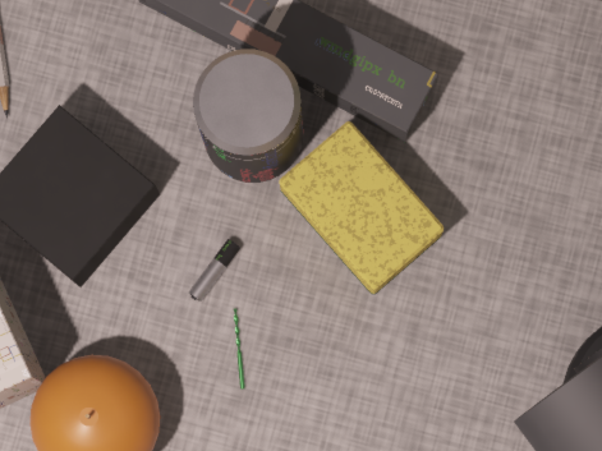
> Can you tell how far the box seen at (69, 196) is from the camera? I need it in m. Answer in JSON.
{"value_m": 1.474}
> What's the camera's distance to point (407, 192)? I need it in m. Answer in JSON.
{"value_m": 1.48}
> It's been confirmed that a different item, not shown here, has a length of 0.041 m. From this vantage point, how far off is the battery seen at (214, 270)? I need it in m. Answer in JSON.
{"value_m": 1.502}
